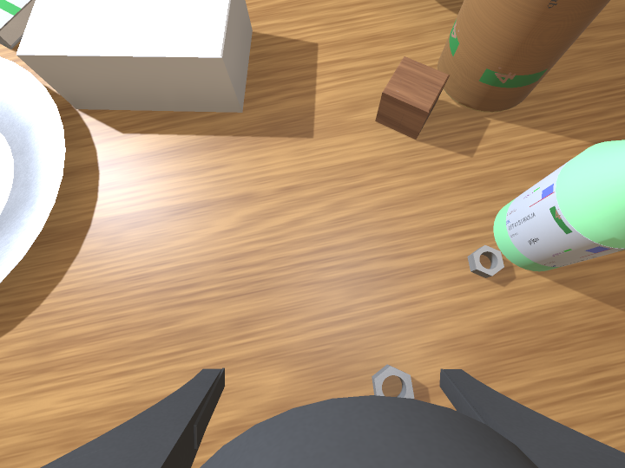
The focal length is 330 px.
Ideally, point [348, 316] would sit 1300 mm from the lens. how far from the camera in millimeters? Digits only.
196
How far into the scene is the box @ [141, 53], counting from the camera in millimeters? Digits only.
191
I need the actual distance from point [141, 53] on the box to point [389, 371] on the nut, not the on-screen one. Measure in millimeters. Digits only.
225
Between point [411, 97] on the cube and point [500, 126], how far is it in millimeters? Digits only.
75
